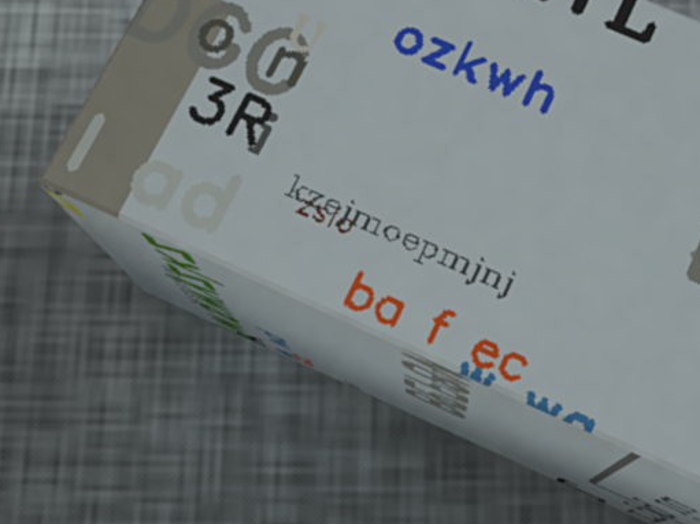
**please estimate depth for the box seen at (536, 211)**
7.4 inches.

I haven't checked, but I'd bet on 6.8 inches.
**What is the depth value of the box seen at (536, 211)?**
7.4 inches.

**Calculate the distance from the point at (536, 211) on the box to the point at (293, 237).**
1.5 inches.

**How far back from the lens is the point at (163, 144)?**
7.6 inches.

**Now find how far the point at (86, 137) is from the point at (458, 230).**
2.4 inches.

